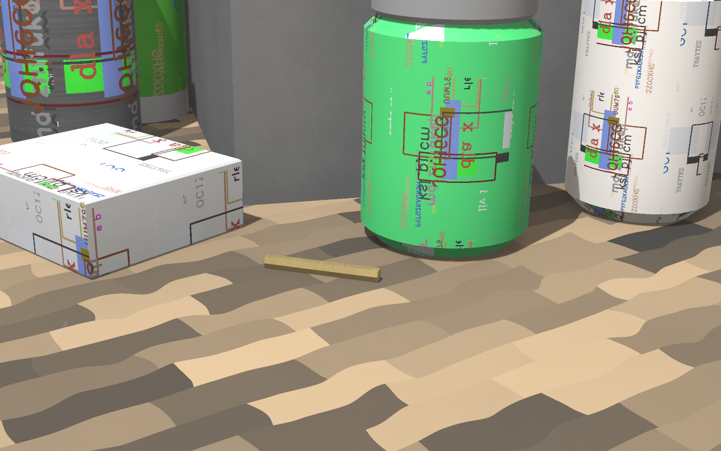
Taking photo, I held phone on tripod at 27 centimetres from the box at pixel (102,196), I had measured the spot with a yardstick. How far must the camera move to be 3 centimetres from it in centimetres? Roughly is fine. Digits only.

24

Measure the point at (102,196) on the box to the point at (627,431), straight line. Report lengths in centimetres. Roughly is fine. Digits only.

16

